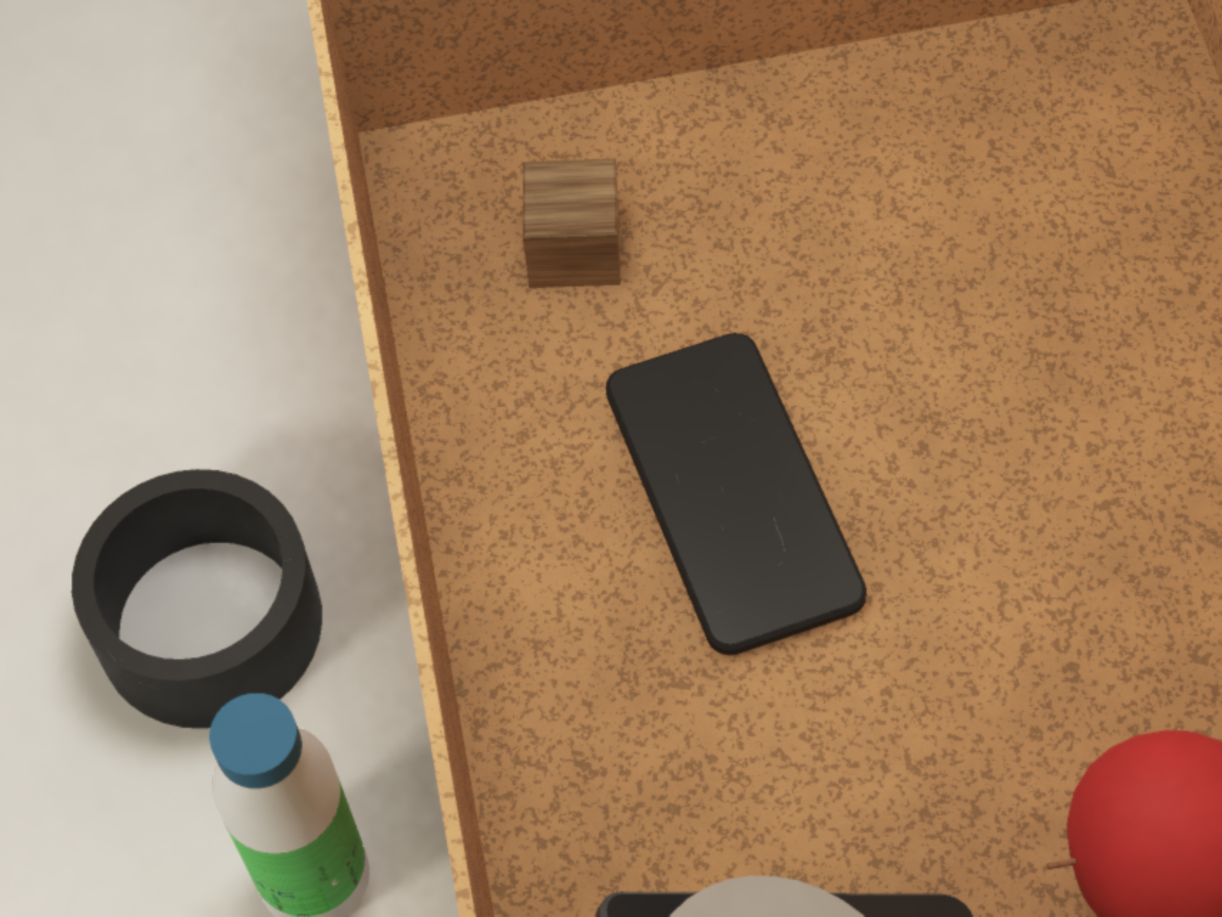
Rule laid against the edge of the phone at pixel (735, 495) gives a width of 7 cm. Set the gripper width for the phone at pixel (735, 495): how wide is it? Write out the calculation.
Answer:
True span = 7.0 cm, as given
Answer: 7.0 cm
